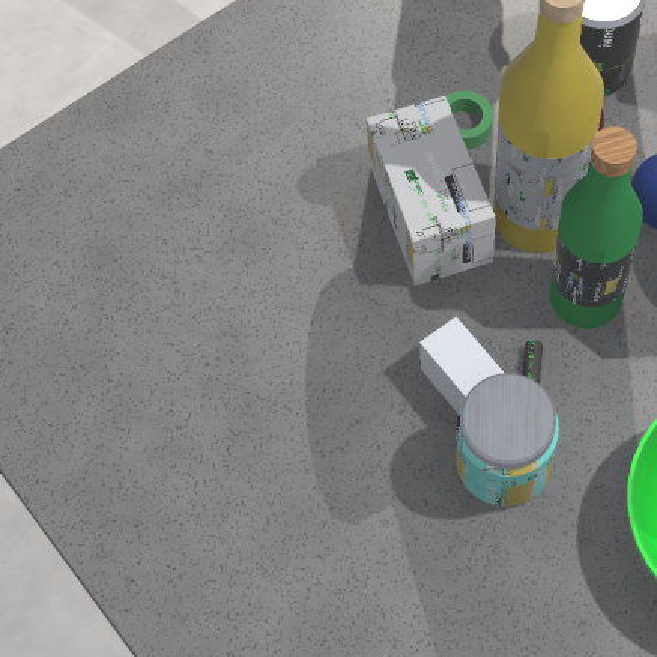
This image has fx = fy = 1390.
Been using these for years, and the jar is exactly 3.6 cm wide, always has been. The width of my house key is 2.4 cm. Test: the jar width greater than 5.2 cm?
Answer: No
